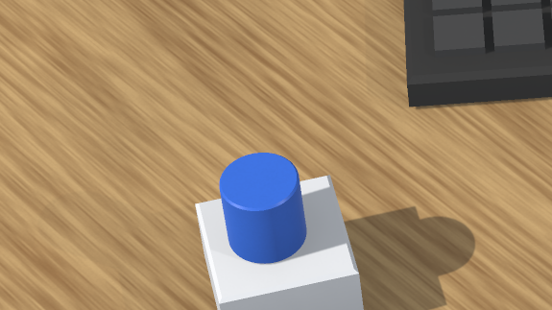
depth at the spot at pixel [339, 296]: 833 millimeters.
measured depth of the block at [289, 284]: 826 millimeters.
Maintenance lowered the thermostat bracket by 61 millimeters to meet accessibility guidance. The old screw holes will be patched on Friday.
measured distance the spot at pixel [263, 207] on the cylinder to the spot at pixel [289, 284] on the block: 26 millimeters.
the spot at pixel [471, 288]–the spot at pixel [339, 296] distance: 45 millimeters.
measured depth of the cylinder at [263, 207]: 815 millimeters.
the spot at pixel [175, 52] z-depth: 937 millimeters.
